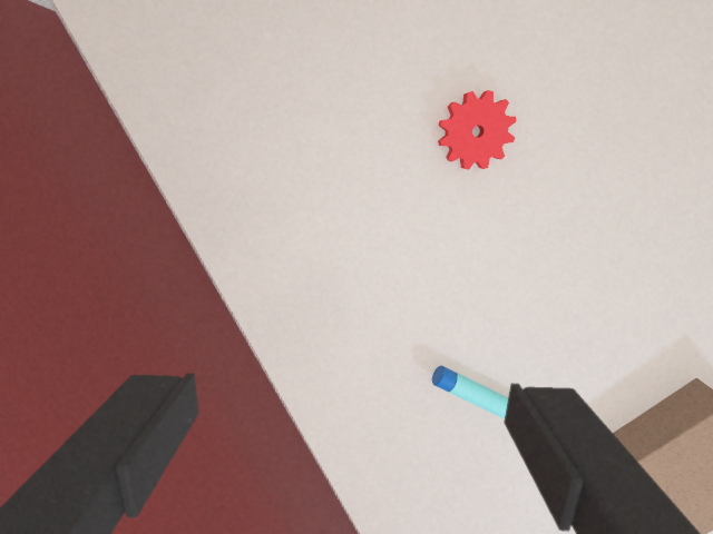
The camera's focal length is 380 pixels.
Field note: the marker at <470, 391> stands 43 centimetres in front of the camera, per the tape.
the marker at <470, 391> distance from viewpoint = 43 centimetres
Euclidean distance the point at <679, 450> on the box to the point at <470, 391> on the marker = 24 centimetres
